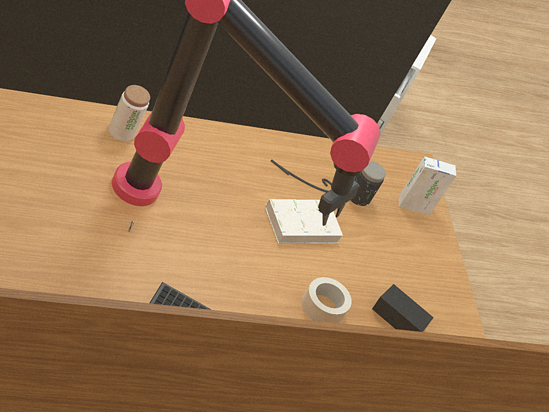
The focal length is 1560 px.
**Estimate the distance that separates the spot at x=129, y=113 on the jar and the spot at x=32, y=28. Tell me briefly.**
My estimate is 0.53m.

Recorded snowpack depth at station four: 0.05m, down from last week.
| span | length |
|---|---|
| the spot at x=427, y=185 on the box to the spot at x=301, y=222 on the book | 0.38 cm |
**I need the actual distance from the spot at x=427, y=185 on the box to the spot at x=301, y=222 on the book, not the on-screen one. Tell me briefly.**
I think there's been a mix-up: it looks like 0.38m, not 0.38 cm.

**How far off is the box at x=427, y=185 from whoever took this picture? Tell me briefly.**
It's 4.08m away.

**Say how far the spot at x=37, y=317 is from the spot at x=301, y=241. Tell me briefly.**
Somewhere around 1.17m.

